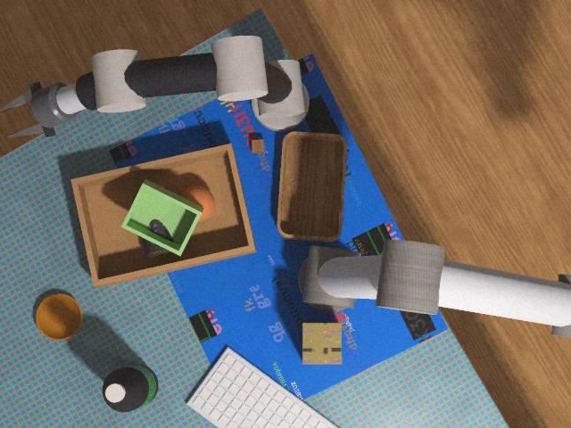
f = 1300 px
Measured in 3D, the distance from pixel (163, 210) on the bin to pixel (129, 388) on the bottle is 35 cm.
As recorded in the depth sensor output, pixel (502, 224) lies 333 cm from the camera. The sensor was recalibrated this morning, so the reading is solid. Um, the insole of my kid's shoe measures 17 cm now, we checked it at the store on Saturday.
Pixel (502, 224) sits 333 cm from the camera.
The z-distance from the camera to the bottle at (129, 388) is 218 cm.
